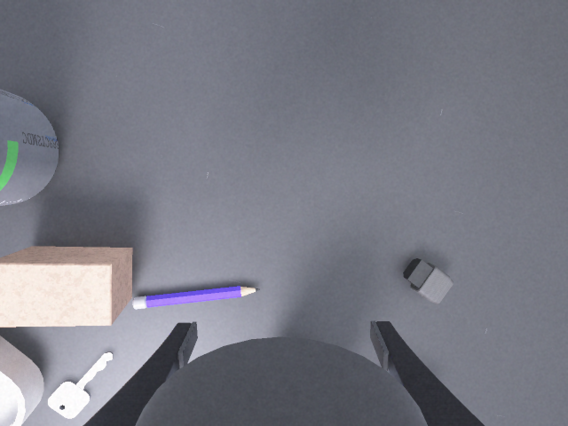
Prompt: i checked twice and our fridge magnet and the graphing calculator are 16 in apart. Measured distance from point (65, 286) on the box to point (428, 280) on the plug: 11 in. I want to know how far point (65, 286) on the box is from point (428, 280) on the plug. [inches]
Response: 11

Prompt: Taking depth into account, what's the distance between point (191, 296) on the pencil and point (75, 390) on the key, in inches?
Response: 4.7

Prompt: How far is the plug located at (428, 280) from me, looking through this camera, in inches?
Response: 12.9

